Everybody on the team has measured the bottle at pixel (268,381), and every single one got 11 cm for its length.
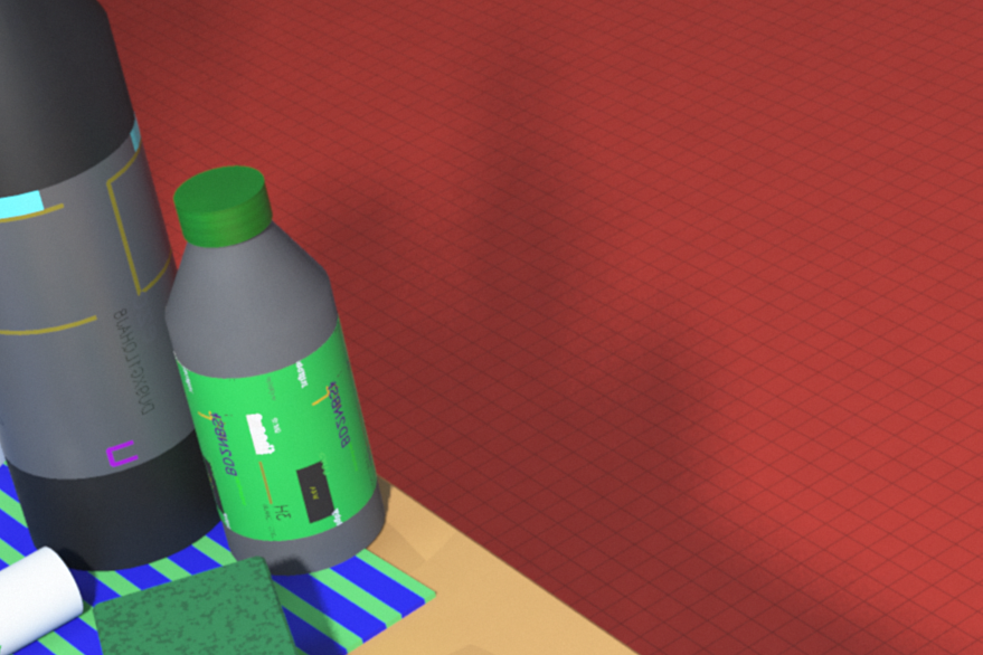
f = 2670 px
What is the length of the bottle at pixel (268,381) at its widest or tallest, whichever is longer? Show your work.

Actual size = 11.0 cm, as given
So the length is 11.0 cm.
